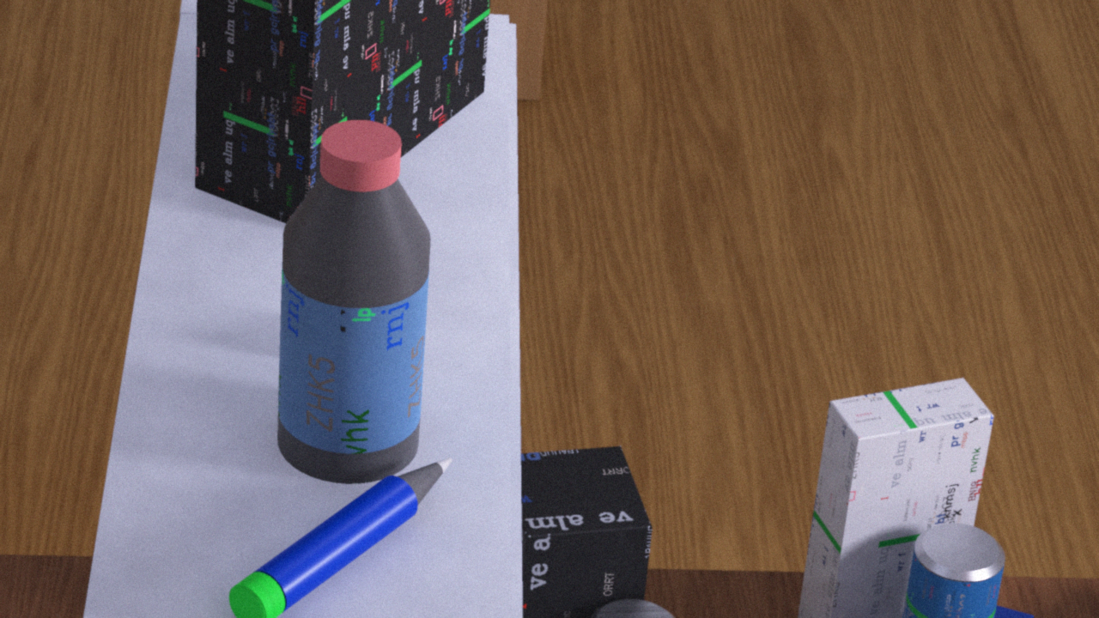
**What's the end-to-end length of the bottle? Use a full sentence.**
The span of the bottle along its longest direction is 0.15 m.

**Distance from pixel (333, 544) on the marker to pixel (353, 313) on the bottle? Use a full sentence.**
A straight line from pixel (353, 313) on the bottle to pixel (333, 544) on the marker would be 0.09 m long.

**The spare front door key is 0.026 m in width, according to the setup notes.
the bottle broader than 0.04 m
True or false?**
True.

